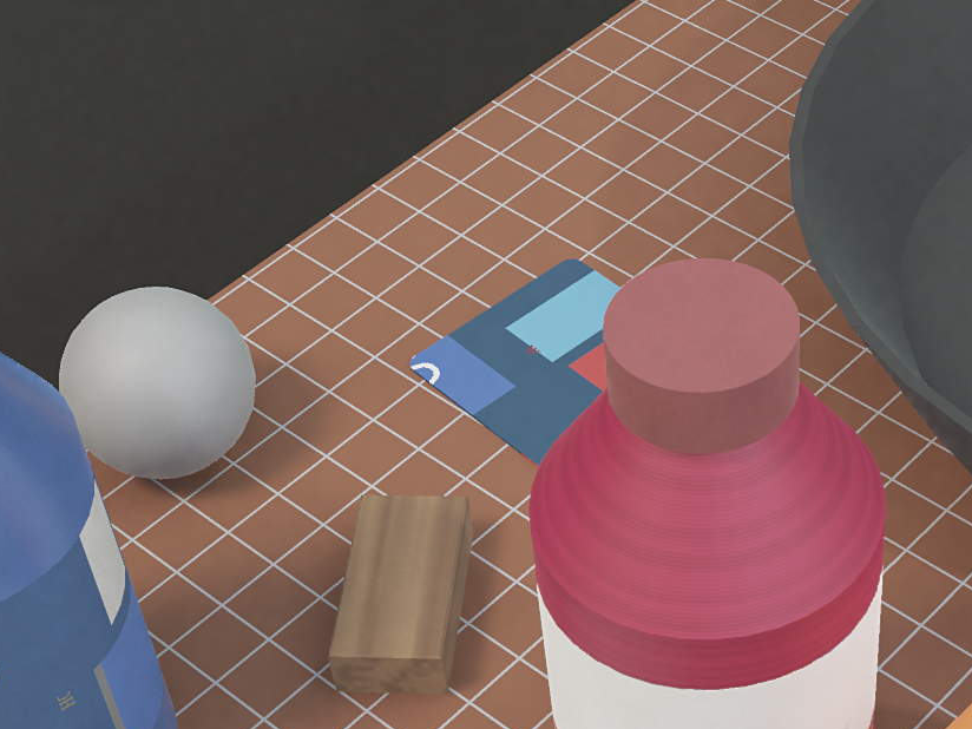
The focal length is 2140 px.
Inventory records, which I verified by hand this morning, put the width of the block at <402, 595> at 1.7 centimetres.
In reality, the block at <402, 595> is 1.7 centimetres wide.
